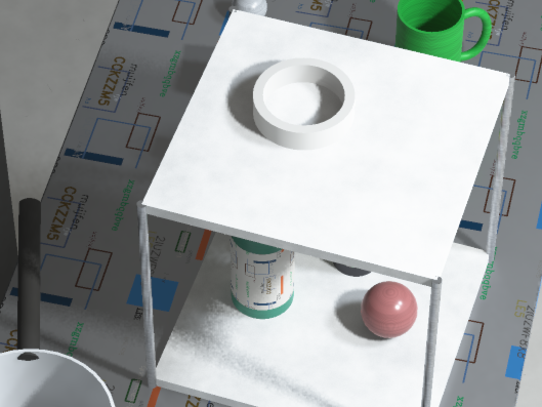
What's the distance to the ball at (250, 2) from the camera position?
approximately 2.66 m

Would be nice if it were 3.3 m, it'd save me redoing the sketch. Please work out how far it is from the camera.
approximately 2.66 m

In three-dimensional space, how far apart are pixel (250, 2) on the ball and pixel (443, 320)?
approximately 0.47 m

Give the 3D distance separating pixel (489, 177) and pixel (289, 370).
approximately 0.34 m

